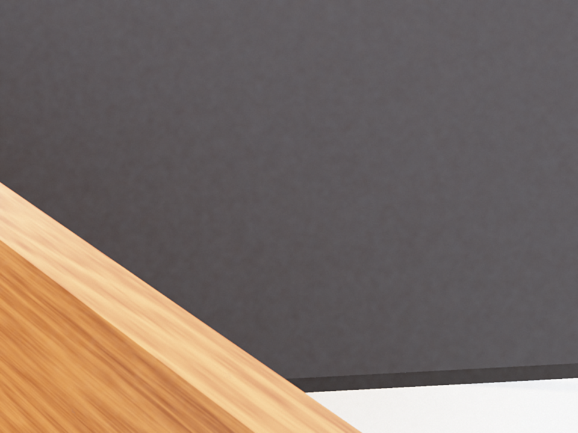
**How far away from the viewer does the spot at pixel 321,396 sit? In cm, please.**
112 cm.

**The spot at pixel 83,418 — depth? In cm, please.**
45.2 cm.

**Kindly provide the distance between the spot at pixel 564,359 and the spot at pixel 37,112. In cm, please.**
35.7 cm.

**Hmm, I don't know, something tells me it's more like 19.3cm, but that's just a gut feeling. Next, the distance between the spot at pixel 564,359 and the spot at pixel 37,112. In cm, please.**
35.7 cm.

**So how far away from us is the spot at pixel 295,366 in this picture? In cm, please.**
92.5 cm.

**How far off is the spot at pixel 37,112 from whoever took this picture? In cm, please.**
85.2 cm.

